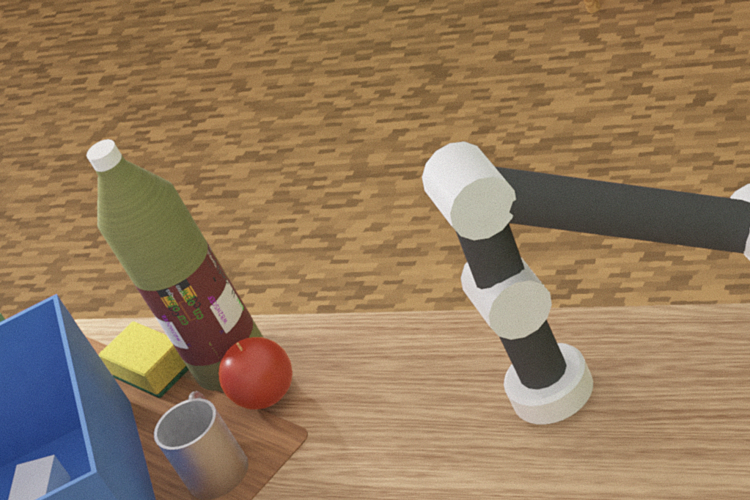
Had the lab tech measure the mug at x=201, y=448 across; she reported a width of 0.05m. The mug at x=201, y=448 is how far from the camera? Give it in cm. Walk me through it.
Real size ≈ 5.0 cm (as stated)
Edge pixels: (174, 467), (229, 429)
Size in the image = sqrt((229 - 174)^2 + (467 - 429)^2) = 67 px
Focal length ≈ 1830 px
Depth = focal length * real size / size in the image = 1830 * 5.0 / 67 = 136.6 cm
